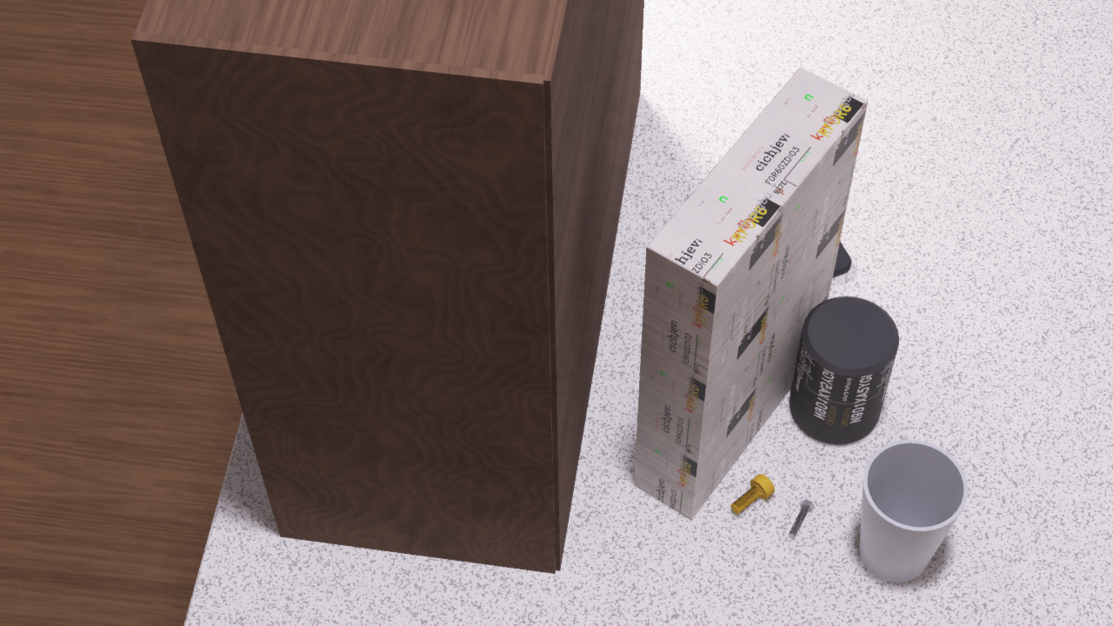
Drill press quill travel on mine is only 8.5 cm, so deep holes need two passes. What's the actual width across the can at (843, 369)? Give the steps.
Depth ≈ 136.1 cm
Edge pixels: (797, 358), (888, 382)
Apparent span = √((888 − 797)² + (382 − 358)²) = 94 px
Focal length ≈ 1770 px
True span = depth × apparent span ÷ focal length = 136.1 × 94 ÷ 1770 = 7.2 cm
